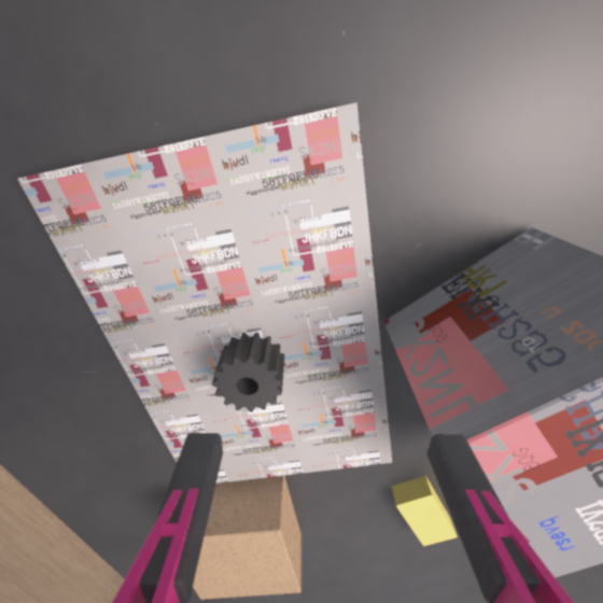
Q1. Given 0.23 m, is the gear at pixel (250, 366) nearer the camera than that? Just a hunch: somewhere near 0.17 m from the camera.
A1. yes

